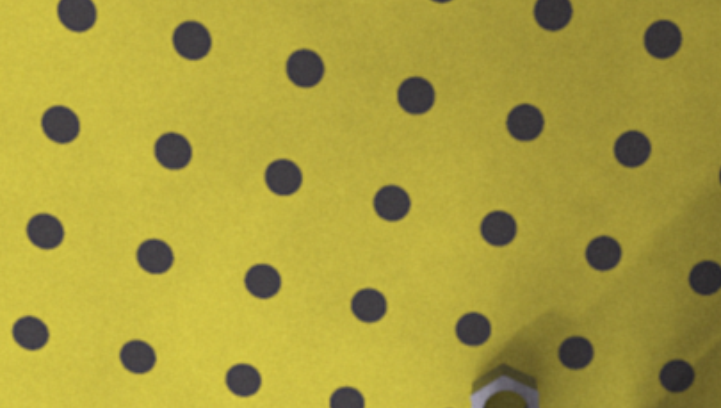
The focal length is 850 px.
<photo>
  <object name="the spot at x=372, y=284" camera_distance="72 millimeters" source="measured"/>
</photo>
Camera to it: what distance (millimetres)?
72 millimeters

